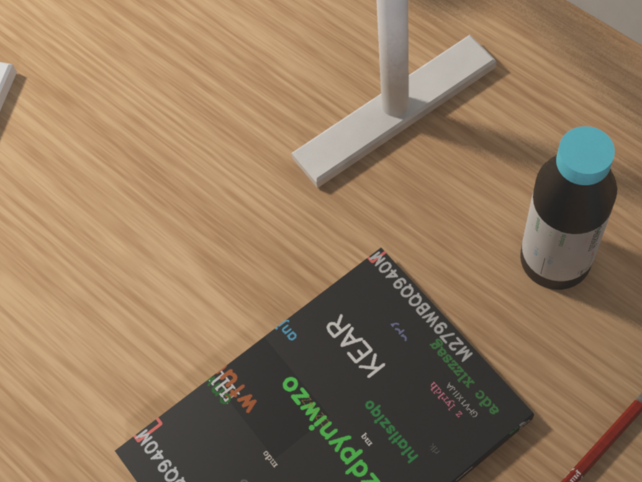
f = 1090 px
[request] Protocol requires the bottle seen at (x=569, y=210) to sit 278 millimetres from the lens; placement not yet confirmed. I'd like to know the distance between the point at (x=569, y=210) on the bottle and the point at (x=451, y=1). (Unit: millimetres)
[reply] The direct distance between the point at (x=569, y=210) on the bottle and the point at (x=451, y=1) works out to 261 millimetres.
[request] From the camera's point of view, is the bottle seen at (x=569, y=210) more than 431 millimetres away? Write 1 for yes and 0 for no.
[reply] 1
